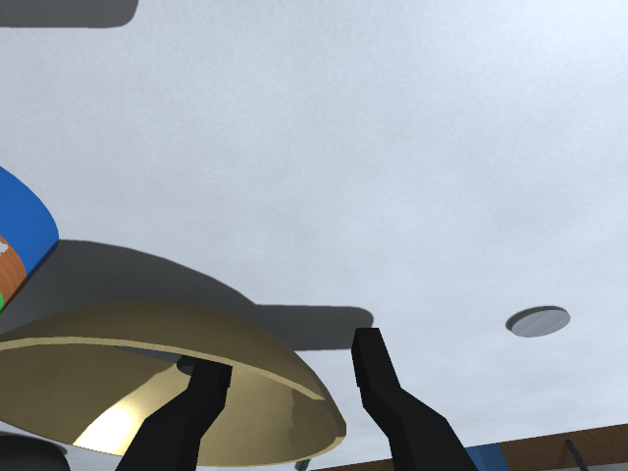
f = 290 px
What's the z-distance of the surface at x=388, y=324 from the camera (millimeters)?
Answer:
Around 122 mm
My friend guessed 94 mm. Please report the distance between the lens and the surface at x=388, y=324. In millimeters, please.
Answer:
Around 122 mm
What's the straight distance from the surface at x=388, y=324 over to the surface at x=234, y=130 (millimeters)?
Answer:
Around 94 mm
